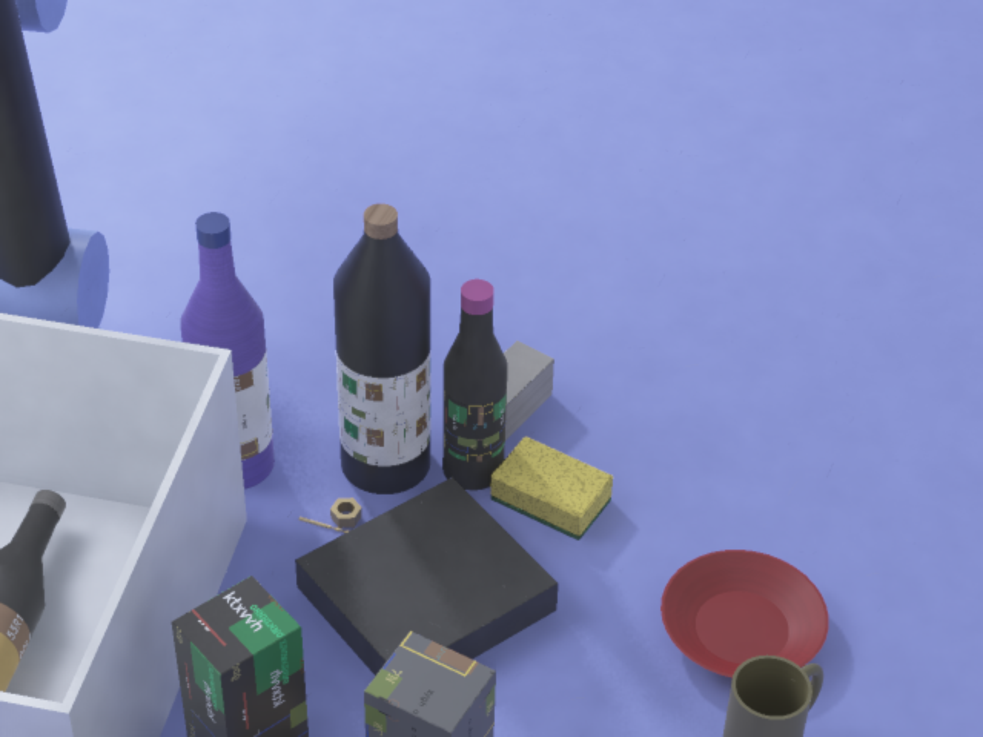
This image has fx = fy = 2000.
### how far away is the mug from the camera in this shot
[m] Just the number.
1.69

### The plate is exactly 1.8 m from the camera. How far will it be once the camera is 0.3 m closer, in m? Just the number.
1.5

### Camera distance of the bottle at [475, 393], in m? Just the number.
1.82

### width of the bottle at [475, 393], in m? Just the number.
0.06

